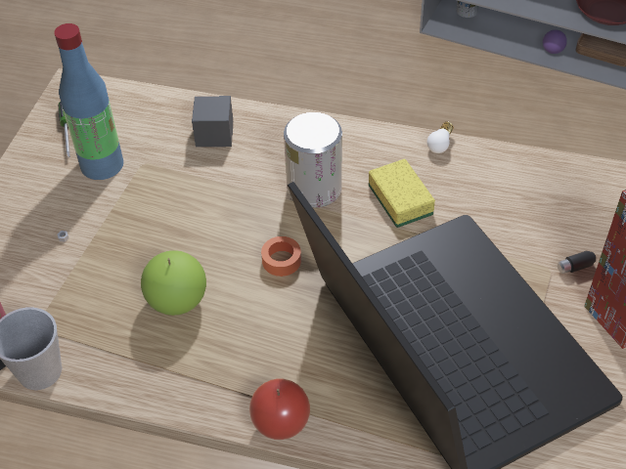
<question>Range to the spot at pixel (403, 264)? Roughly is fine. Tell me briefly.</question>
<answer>48 inches or so.</answer>
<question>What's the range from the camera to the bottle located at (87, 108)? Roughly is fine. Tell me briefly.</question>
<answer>Estimated at 49 inches.</answer>
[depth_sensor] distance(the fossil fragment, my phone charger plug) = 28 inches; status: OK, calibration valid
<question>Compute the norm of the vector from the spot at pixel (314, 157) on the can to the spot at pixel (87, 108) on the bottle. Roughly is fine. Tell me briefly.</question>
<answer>~12 inches</answer>
